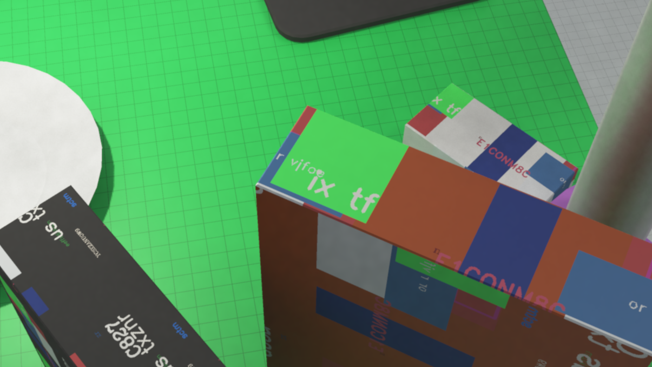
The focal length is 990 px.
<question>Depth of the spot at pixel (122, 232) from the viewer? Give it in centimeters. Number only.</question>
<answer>80.5</answer>
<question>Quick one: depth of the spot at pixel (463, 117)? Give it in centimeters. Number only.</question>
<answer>79.6</answer>
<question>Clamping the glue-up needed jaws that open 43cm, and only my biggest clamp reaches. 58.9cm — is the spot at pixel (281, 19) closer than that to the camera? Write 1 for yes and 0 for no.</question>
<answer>0</answer>
